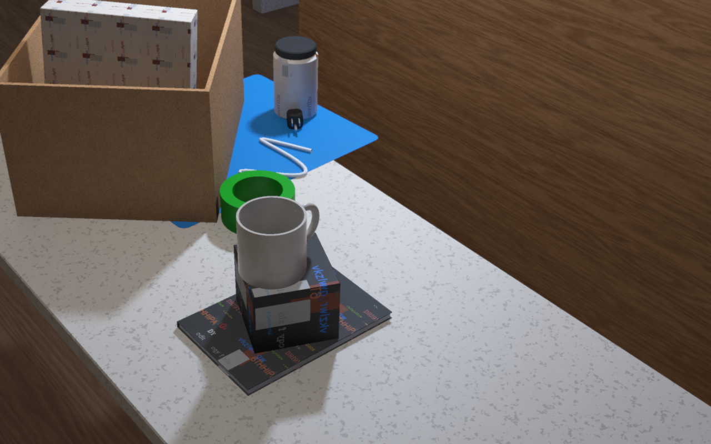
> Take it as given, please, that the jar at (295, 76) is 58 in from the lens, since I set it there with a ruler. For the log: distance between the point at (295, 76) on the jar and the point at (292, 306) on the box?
21 in
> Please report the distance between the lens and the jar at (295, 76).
58 in
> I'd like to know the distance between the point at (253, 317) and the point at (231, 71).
19 in
